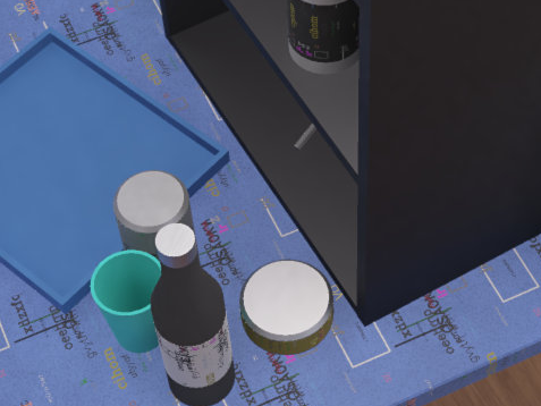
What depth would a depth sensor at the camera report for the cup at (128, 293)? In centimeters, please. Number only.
126.4

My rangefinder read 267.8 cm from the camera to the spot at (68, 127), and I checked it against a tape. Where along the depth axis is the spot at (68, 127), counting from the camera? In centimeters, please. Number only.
267.8

